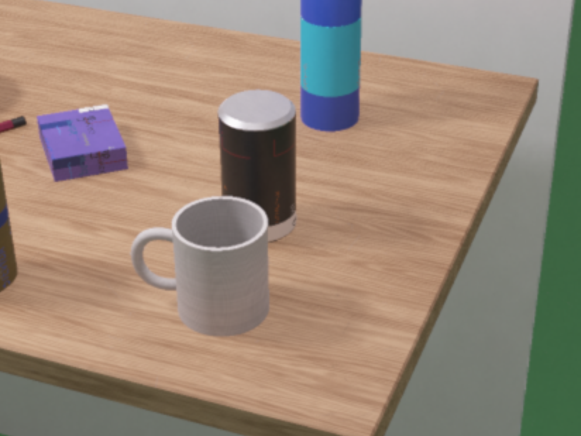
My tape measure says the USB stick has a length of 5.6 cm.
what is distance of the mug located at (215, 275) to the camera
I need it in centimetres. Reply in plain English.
Around 100.1 cm.
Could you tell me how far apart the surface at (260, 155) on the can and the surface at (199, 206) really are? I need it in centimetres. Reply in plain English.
About 7.6 cm apart.
